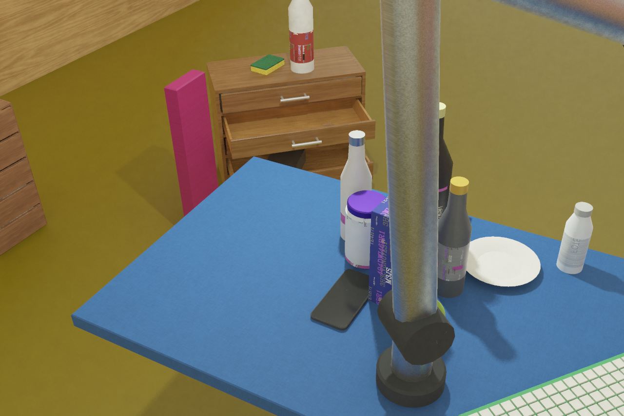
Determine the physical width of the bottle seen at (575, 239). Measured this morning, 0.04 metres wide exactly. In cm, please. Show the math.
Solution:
Real span ≈ 4.0 cm (as stated)
So the width is 4.0 cm.
